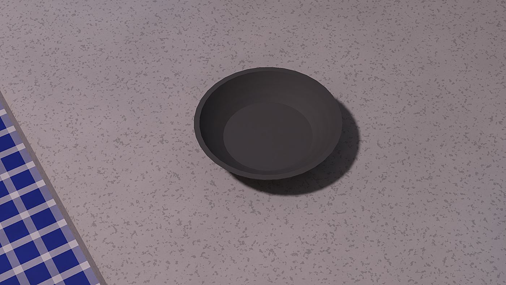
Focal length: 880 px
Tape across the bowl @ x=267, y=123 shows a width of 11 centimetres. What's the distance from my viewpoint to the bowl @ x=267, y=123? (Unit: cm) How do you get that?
Real span = 11.0 cm (from the question)
Edges: (193, 126), (341, 121)
Span in the image = sqrt((341 - 193)^2 + (126 - 121)^2) = 148 px
Depth = focal length * real span / span in the image = 880 * 11.0 / 148 = 65.4 cm
